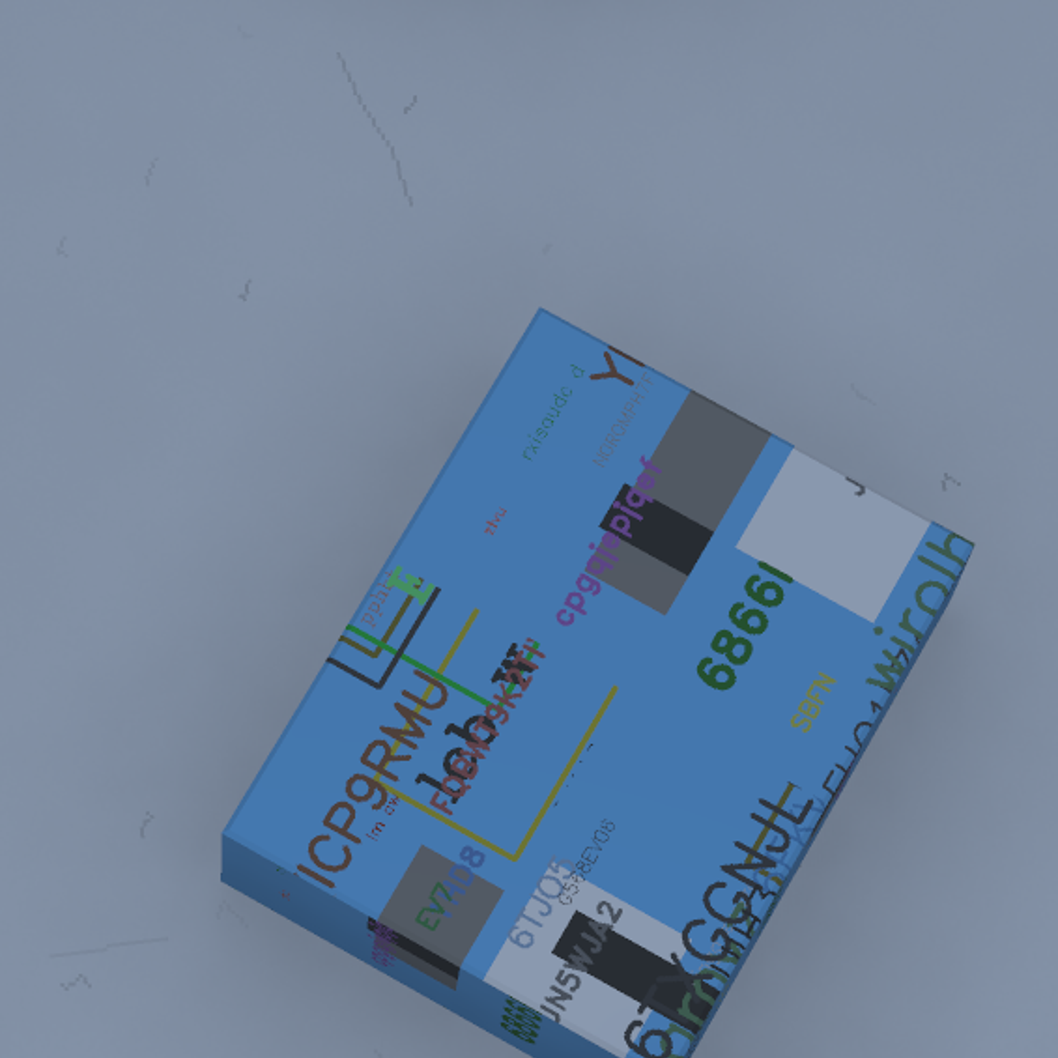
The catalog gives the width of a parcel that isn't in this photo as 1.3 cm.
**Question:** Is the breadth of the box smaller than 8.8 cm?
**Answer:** yes

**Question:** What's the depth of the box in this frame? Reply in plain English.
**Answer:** The box sits 76.2 cm from the camera.

